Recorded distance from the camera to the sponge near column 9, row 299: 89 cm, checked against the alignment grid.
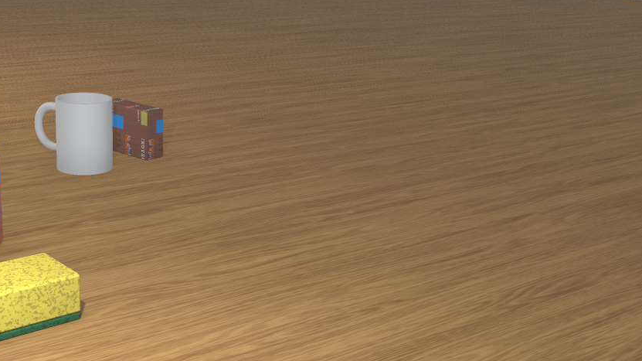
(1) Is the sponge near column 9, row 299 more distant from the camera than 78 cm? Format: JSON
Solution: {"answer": true}
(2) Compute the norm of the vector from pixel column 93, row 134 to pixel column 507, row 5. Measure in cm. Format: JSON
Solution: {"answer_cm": 289}
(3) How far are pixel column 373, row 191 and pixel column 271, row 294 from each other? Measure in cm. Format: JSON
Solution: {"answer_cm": 41}
